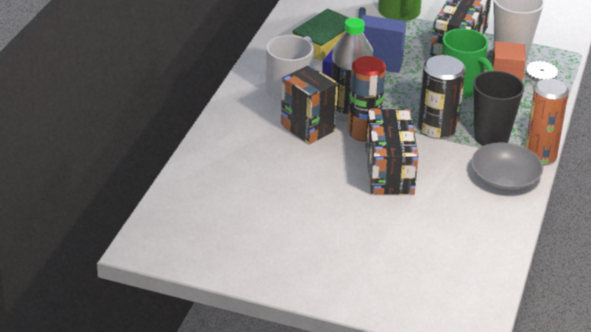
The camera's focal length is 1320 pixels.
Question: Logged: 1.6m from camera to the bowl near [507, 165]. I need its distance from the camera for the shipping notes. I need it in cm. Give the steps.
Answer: Depth ≈ 160.0 cm (as stated)
So the depth is 160.0 cm.
